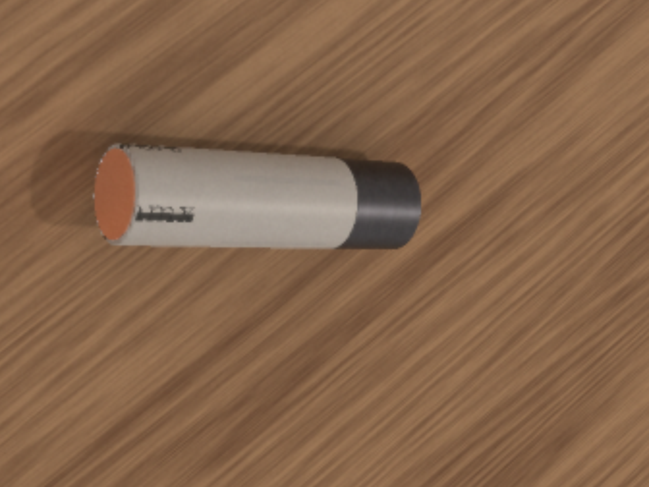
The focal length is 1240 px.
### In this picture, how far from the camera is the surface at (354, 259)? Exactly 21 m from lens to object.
That 21 m doesn't fit this picture. I'd estimate 21 cm.

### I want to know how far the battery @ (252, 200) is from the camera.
17.7 cm.

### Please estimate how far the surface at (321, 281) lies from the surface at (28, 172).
5.7 cm.

